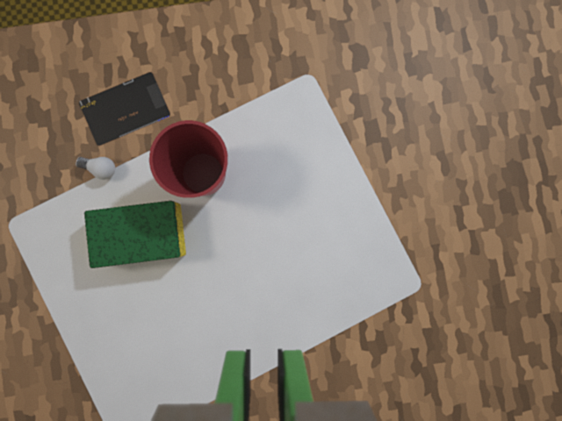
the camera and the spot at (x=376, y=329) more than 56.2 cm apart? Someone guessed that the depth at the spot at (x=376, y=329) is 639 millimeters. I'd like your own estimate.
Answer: no
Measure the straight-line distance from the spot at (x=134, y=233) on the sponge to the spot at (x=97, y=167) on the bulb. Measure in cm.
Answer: roughly 8.2 cm
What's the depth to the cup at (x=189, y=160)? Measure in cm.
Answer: roughly 46.5 cm
